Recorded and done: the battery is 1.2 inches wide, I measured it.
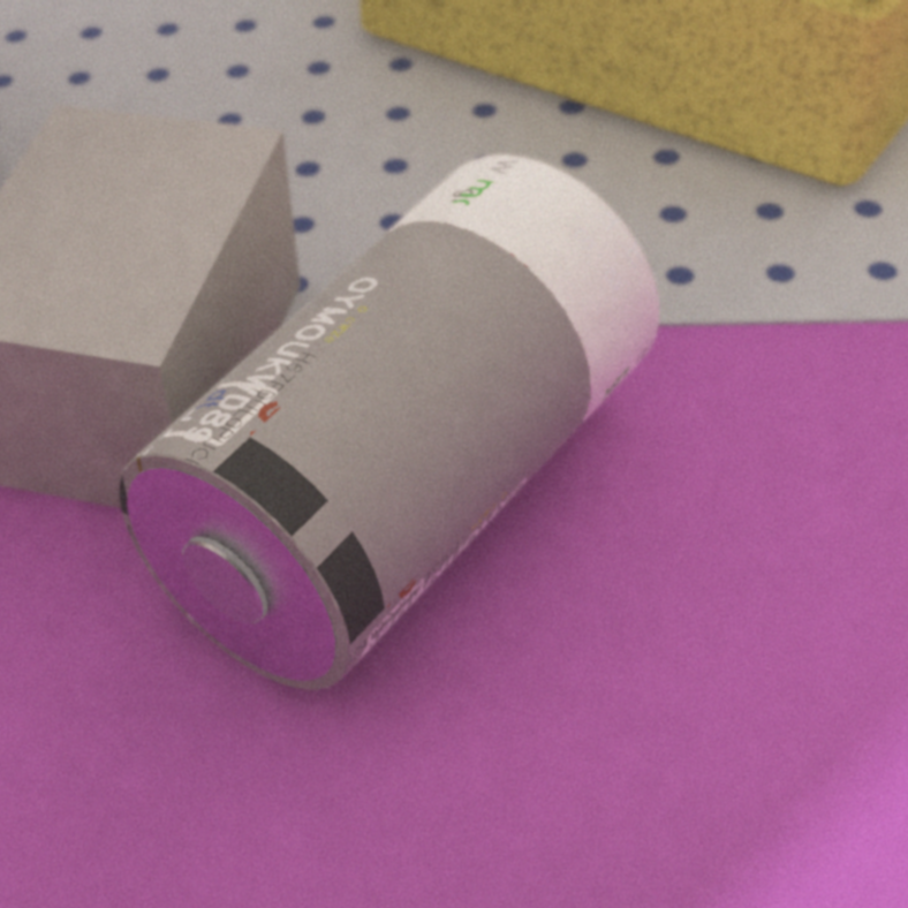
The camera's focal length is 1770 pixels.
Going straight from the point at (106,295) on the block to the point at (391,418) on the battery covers 1.6 inches.
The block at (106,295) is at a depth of 8 inches.
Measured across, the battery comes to 1.2 inches.
